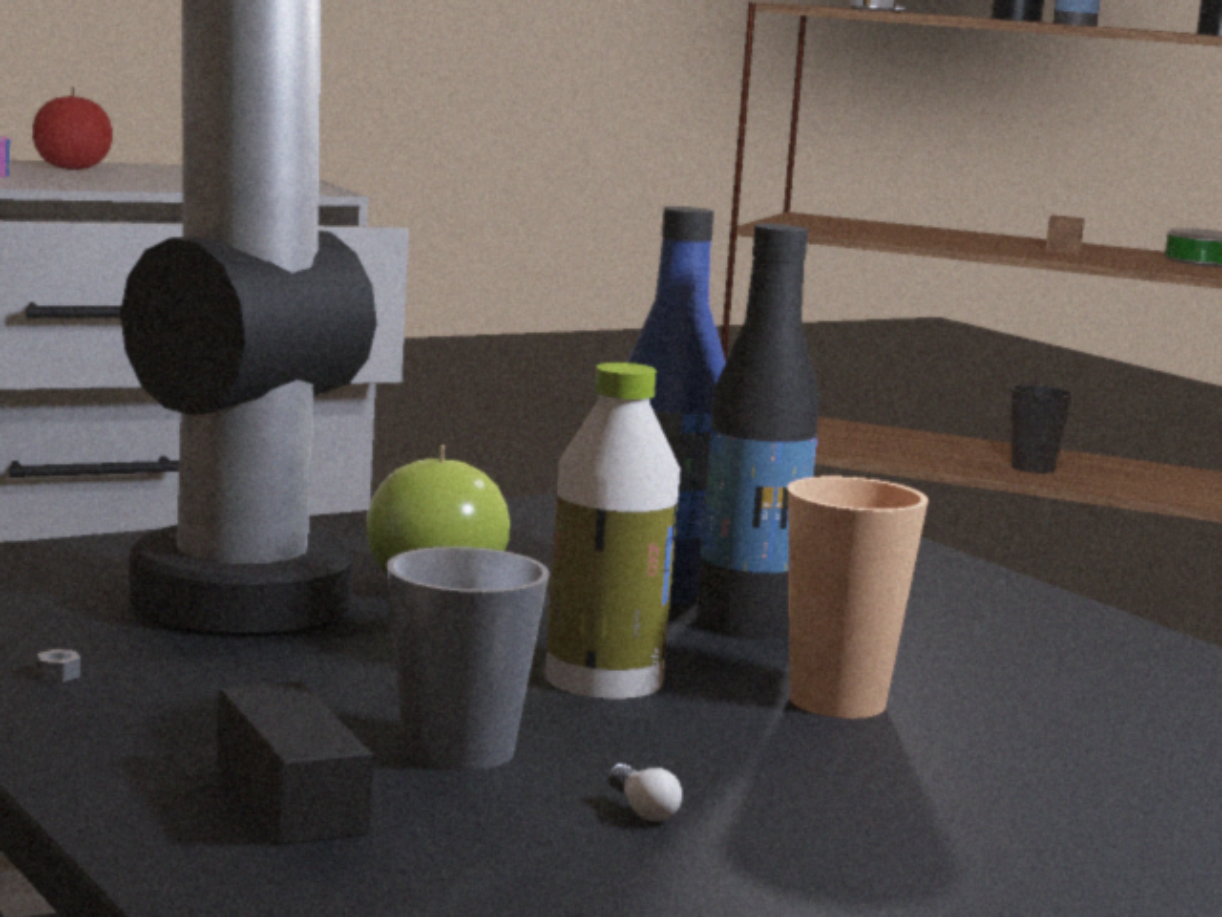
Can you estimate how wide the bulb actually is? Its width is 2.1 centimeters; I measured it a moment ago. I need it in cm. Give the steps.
Real size: about 2.1 cm (from the question)
Answer: 2.1 cm
